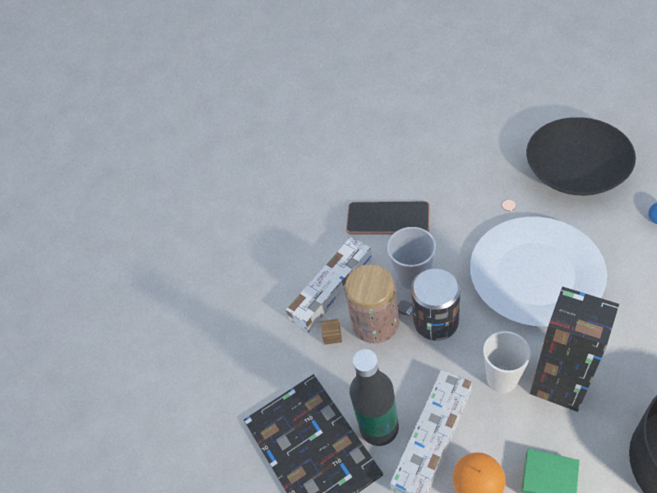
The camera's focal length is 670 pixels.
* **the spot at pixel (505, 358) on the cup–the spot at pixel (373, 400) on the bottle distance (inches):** 10.2
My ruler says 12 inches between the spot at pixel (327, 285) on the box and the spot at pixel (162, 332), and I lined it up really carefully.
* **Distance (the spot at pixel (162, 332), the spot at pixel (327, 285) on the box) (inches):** 12
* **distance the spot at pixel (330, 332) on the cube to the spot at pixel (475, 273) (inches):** 10.4
